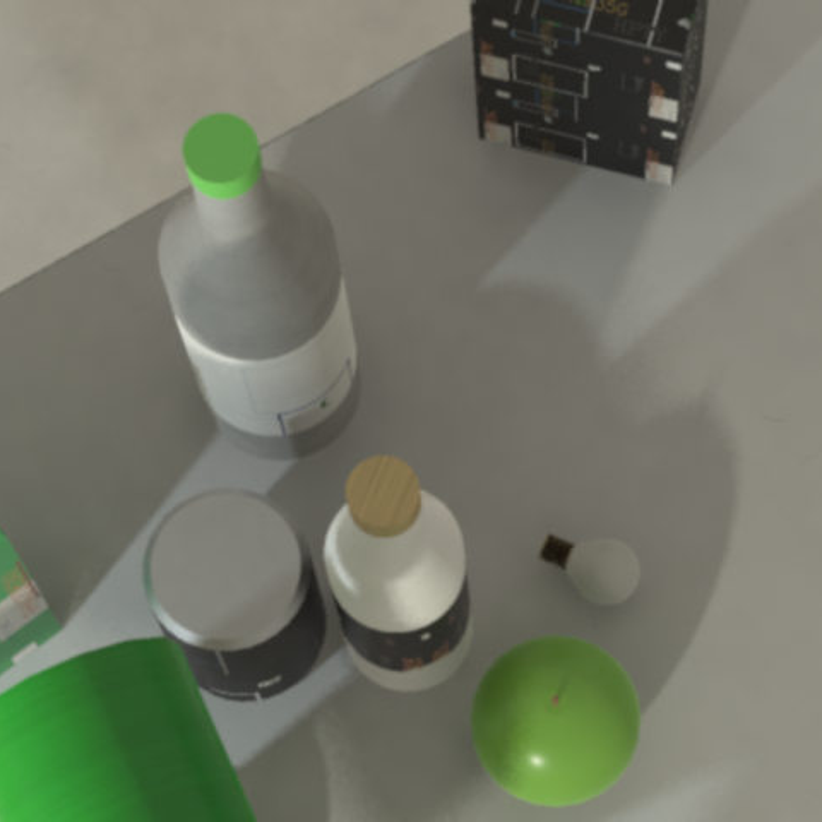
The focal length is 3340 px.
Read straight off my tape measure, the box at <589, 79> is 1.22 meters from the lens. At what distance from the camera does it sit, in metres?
1.22 meters
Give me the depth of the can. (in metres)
Approximately 1.16 meters
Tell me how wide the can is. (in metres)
Approximately 0.06 meters
